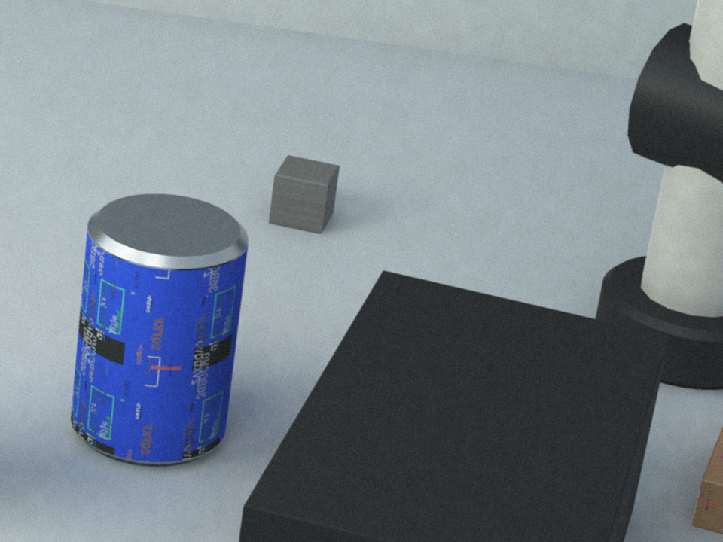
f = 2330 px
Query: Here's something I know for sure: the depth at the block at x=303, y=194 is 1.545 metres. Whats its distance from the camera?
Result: 1.545 metres.
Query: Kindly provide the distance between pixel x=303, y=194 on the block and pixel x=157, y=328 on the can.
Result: 0.341 metres.
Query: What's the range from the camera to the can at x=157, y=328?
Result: 1.221 metres.
